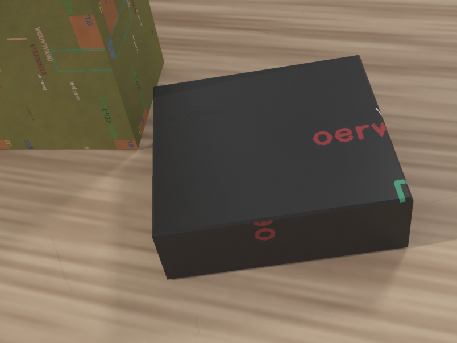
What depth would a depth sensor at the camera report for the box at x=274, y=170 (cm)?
20.9 cm
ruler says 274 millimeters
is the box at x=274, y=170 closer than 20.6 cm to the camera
no
